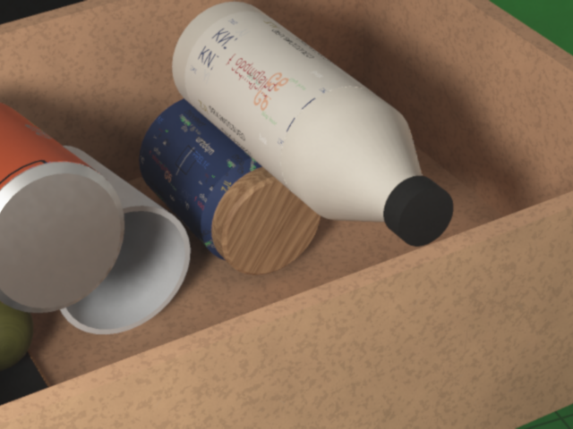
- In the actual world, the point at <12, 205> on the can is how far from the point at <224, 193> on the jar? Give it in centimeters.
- ~15.9cm
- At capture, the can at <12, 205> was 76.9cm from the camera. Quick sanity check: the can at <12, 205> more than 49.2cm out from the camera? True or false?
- true
